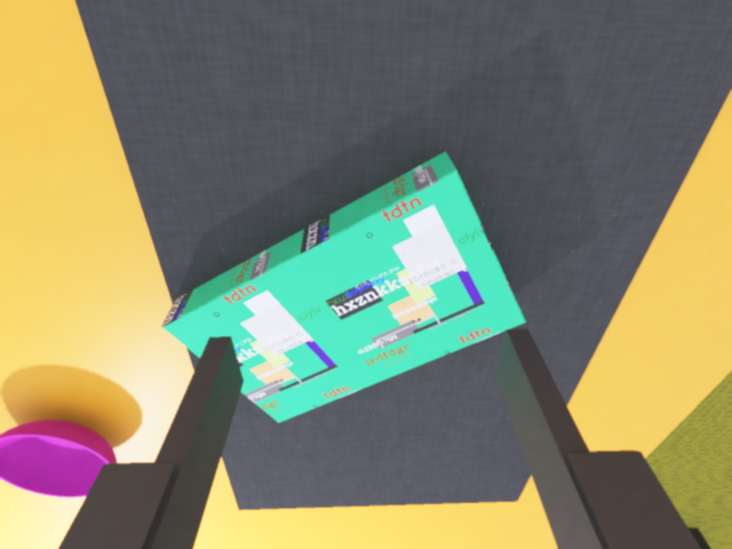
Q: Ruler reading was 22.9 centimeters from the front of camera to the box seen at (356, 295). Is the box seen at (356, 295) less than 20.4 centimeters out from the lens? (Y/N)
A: N.
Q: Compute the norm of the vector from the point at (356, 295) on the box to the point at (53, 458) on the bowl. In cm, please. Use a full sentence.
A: Taking depth into account, the point at (356, 295) on the box and the point at (53, 458) on the bowl are 32.2 centimeters apart.
